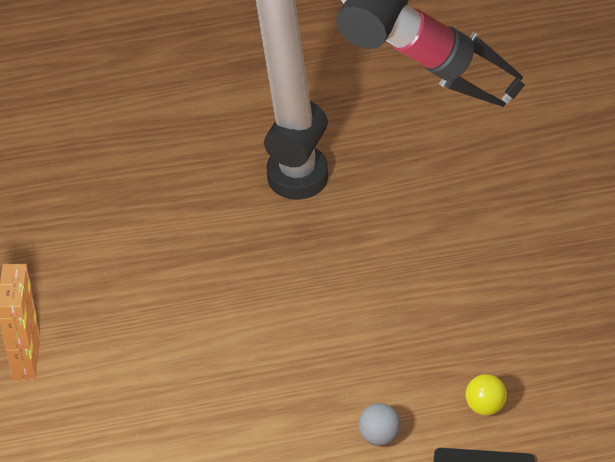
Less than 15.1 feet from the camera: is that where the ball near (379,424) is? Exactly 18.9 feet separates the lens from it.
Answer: nope
